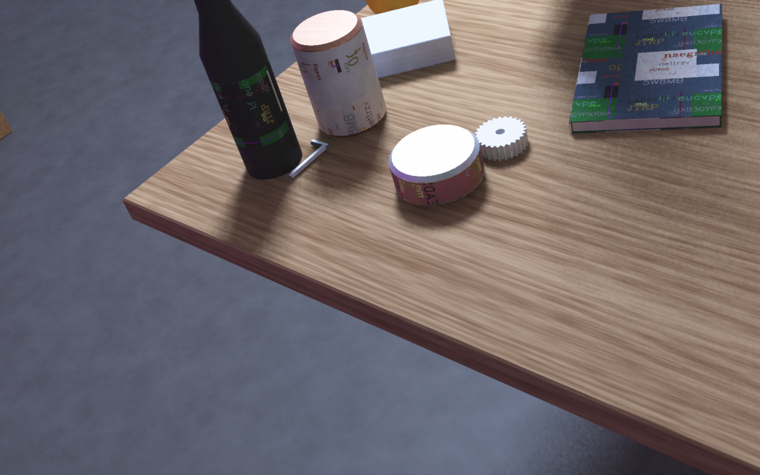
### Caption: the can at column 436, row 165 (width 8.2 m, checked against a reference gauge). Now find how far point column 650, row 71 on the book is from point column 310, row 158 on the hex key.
34.3 cm.

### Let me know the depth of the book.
91.1 cm.

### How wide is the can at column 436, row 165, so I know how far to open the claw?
I think there's been a mix-up: it looks like 8.2 cm, not 8.2 m.

